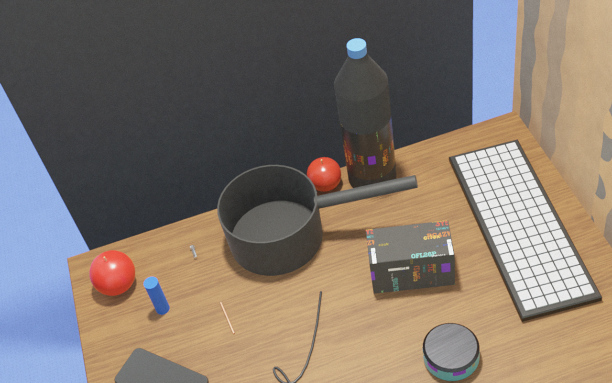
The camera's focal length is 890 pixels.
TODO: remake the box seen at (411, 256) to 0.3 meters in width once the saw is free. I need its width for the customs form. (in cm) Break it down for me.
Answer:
Distance ~ 139.4 cm
Edges: (369, 262), (454, 252)
Span in pixels = sqrt((454 - 369)**2 + (262 - 252)**2) = 86 px
Actual span = distance * span in pixels / focal length = 139.4 * 86 / 890 = 13.5 cm
